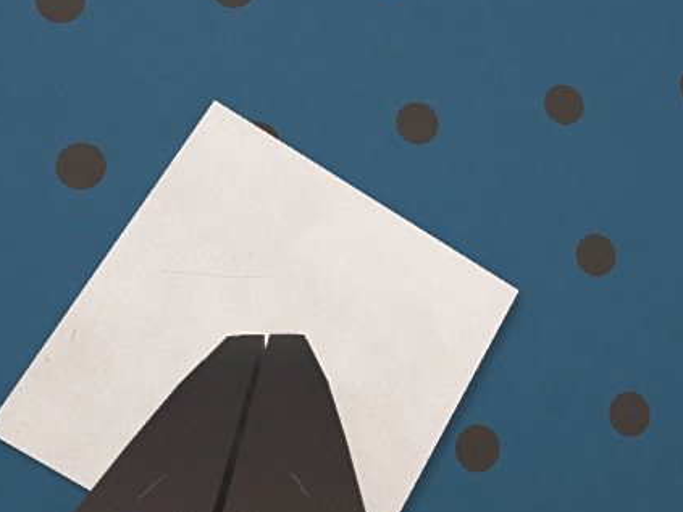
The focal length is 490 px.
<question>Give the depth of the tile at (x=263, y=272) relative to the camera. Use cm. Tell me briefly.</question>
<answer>Estimated at 13.1 cm.</answer>
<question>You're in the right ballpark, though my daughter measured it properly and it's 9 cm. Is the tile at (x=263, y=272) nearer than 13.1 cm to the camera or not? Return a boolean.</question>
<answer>True</answer>
